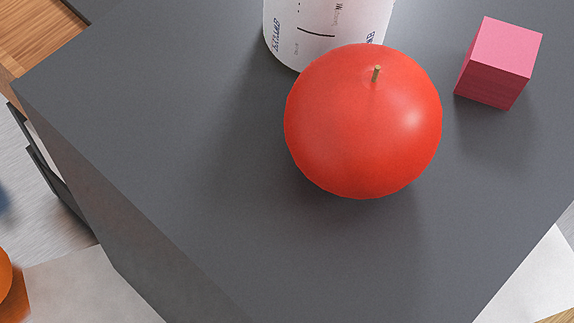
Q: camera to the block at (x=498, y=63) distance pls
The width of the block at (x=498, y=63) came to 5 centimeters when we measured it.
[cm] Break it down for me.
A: True size ≈ 5.0 cm (your figure)
Edge pixels: (466, 53), (530, 74)
Size in pixels = √((530 - 466)² + (74 - 53)²) = 67 px
Focal length ≈ 650 px
Distance from the camera = focal length × true size / size in pixels = 650 × 5.0 / 67 = 48.5 cm
